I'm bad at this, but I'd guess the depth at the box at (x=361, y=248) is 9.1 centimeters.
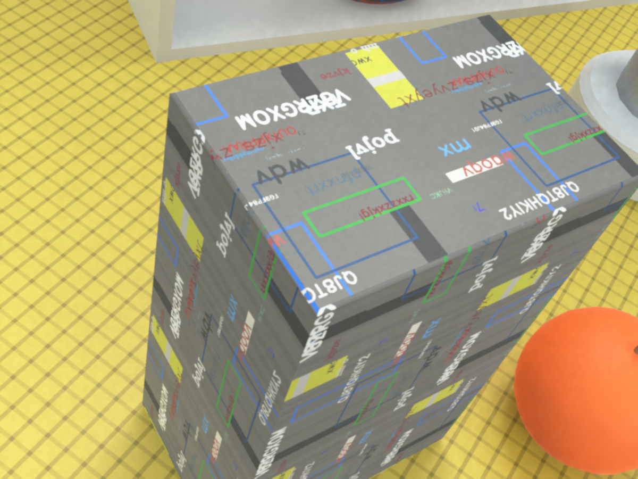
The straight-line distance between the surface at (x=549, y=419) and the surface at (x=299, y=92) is 16.4 centimeters.
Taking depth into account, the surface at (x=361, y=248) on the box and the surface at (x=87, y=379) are 17 centimeters apart.
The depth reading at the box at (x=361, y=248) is 16 centimeters.
